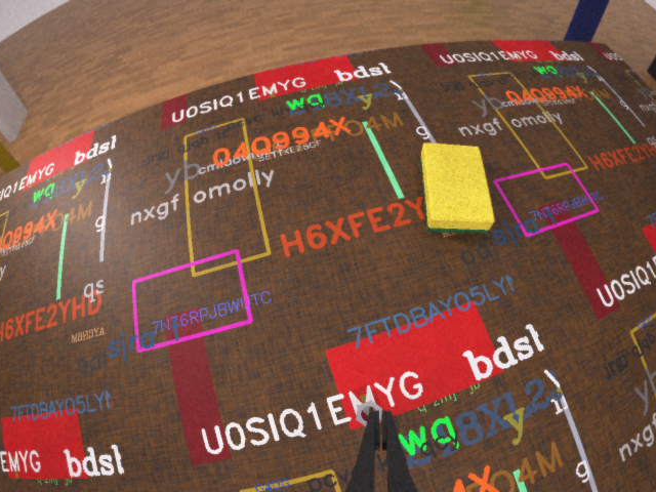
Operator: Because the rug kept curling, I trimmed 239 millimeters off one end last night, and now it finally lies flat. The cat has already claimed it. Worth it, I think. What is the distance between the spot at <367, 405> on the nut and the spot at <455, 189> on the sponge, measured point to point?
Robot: 213 millimeters.
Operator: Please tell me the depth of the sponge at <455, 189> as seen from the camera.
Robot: 330 millimeters.
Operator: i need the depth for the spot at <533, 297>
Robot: 298 millimeters.
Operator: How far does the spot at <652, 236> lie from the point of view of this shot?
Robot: 315 millimeters.
